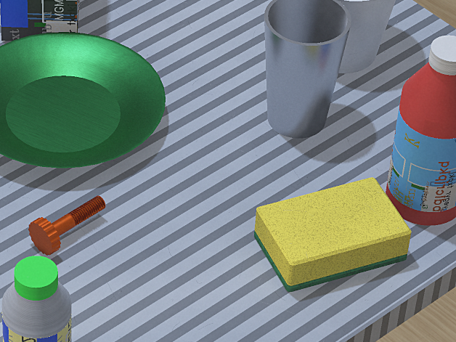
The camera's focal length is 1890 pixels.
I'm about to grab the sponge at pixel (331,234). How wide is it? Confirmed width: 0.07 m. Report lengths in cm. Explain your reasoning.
Real span = 7.0 cm, as given
So the width is 7.0 cm.
